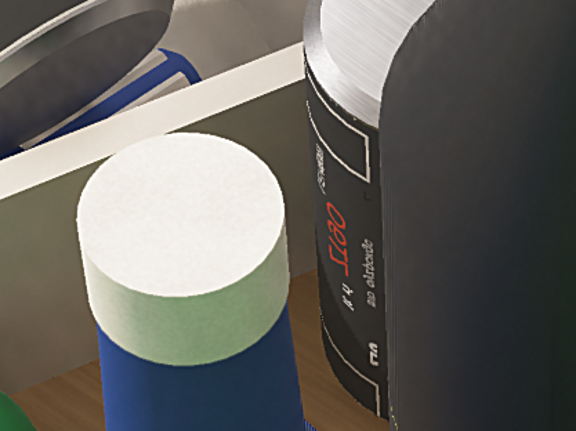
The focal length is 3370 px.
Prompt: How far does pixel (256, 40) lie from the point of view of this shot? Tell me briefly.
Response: 35.5 inches from the camera.

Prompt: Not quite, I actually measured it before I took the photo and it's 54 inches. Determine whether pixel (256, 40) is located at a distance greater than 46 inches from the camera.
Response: Yes.

